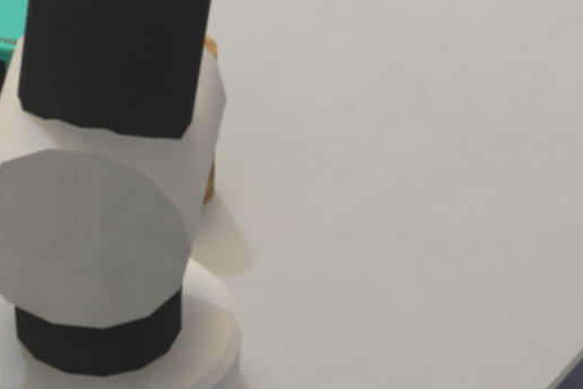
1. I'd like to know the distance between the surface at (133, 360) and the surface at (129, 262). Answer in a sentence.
The straight-line distance between the surface at (133, 360) and the surface at (129, 262) is 0.07m.
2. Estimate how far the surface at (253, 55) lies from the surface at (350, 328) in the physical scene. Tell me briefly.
Straight-line distance, the surface at (350, 328) to the surface at (253, 55): 0.2m.
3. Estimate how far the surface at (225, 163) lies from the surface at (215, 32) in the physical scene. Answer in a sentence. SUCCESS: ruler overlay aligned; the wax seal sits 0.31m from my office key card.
The direct distance between the surface at (215, 32) and the surface at (225, 163) works out to 0.1m.
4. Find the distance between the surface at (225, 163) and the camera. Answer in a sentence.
The distance from the camera to the surface at (225, 163) is 1.69m.
